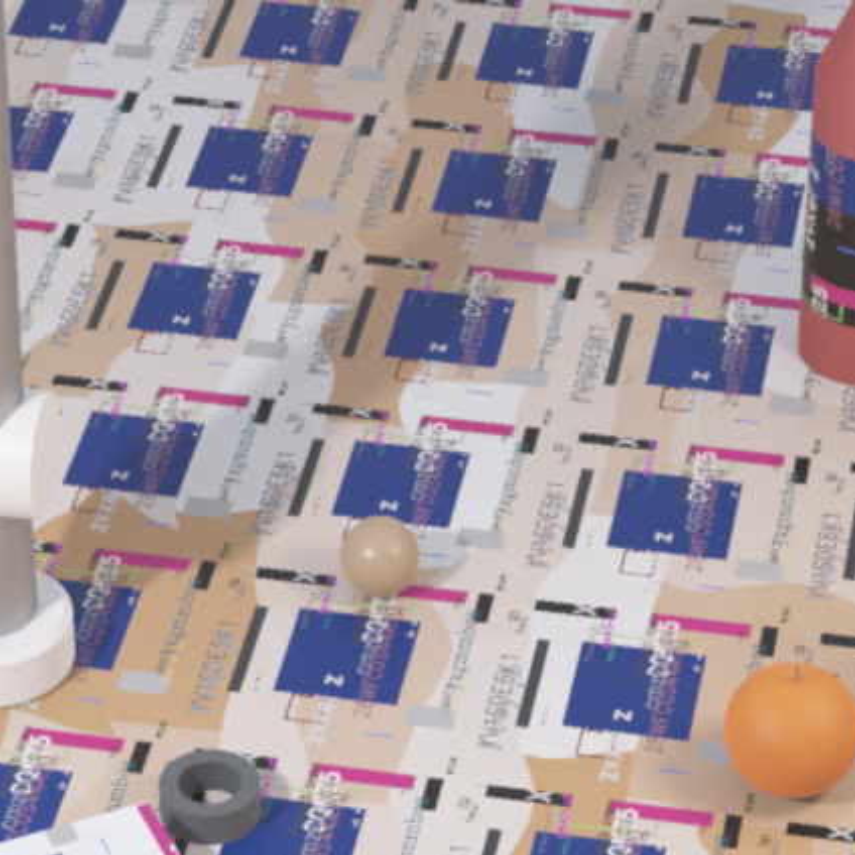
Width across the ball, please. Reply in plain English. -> About 0.04m.
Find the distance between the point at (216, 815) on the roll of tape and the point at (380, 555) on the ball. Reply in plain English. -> Somewhere around 0.2m.
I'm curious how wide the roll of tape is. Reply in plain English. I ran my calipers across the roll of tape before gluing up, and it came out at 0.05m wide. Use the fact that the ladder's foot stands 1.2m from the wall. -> The answer is 0.05m.
